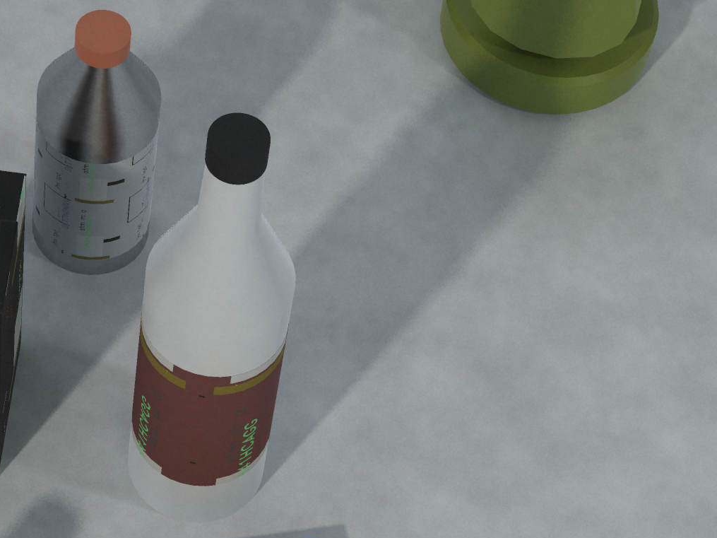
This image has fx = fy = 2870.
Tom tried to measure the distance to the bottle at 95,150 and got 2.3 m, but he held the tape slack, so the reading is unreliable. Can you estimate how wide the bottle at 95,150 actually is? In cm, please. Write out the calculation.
Depth ≈ 159.4 cm
Opposite edges: (35, 139), (156, 145)
Span in pixels = √((156 − 35)² + (145 − 139)²) = 121 px
Real span = depth × span in pixels ÷ focal length = 159.4 × 121 ÷ 2870 = 6.7 cm
